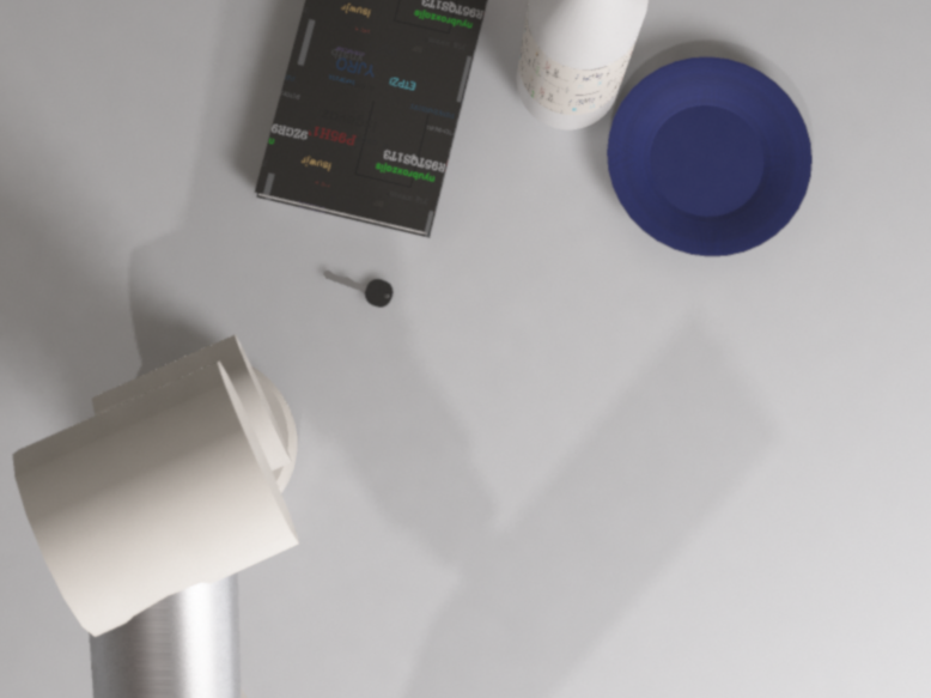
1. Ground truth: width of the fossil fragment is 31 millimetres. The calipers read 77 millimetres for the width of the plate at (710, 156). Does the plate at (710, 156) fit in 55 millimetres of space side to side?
no
